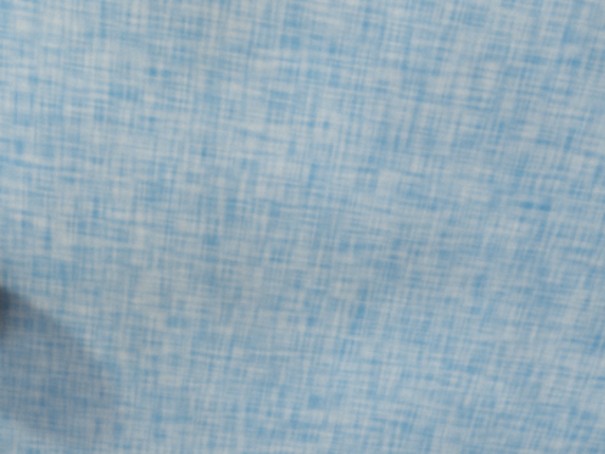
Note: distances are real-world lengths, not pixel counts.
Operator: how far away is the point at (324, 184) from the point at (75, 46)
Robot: 3.5in
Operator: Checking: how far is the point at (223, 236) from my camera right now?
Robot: 9.5in
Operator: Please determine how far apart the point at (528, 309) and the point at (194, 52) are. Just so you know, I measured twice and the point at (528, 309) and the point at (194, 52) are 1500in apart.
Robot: I think there's been a mix-up: it looks like 5.7in, not 1500in.
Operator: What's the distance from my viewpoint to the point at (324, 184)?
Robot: 9.3in
